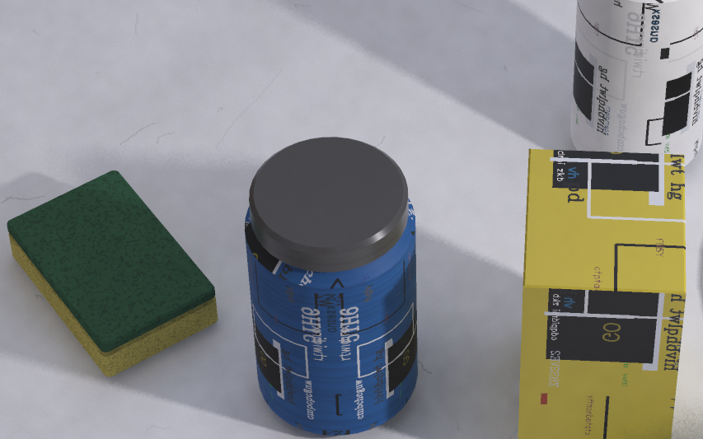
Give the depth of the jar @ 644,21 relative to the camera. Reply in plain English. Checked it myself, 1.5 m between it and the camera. The depth is 1.5 m.
